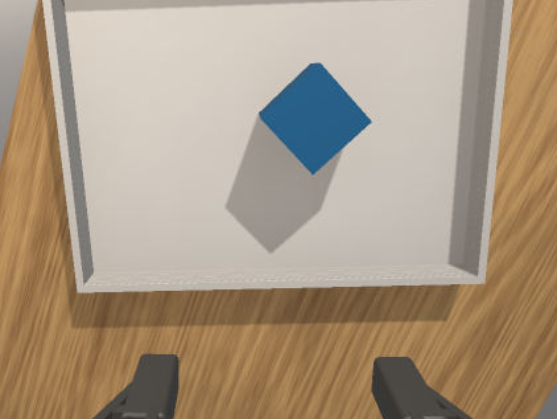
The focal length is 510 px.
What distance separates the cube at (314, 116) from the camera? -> 245mm
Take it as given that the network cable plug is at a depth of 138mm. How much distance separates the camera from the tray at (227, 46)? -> 270mm
